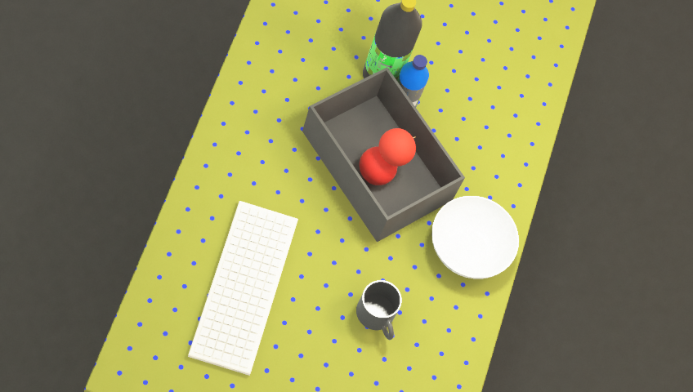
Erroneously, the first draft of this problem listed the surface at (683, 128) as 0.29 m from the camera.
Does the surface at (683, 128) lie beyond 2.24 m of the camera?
yes
